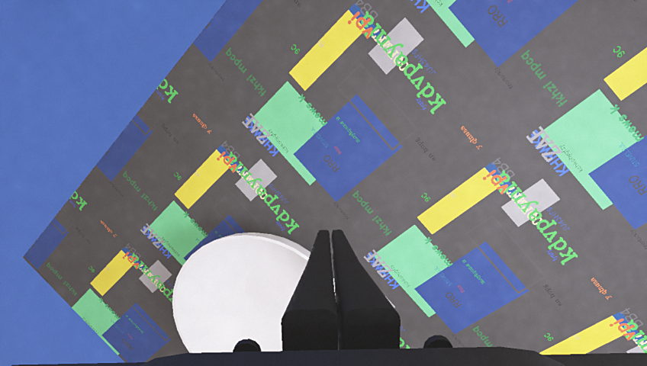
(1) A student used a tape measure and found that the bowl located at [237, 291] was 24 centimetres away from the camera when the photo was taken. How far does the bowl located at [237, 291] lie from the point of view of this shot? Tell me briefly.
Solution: Using the given value, 24 centimetres.
